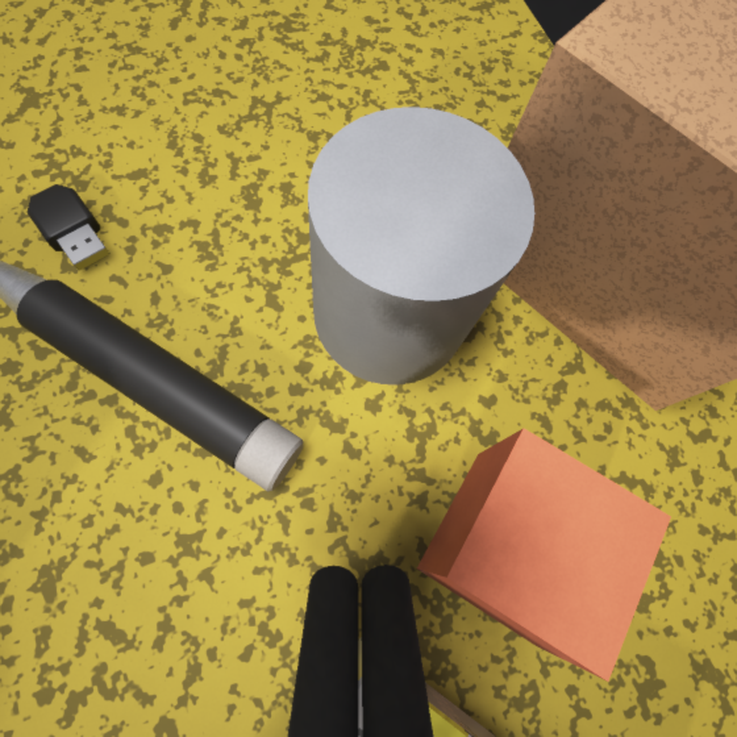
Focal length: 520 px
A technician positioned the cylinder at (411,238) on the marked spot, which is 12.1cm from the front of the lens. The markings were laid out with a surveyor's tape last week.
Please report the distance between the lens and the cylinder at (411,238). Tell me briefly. 12.1cm, as you mentioned.
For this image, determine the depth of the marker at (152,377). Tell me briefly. 15.4cm.
